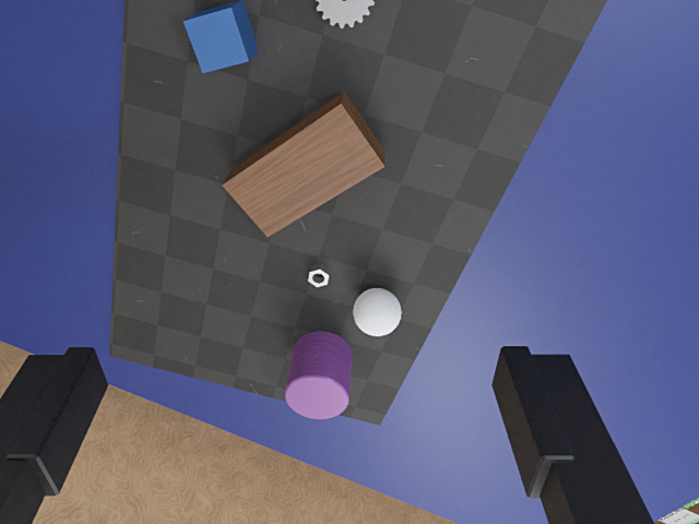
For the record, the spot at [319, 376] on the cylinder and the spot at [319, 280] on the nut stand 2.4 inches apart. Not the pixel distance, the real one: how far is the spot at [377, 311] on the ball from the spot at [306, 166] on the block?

Roughly 3.9 inches.

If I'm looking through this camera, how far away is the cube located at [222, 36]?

Roughly 9.3 inches.

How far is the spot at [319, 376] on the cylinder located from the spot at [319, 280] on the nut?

2.4 inches.

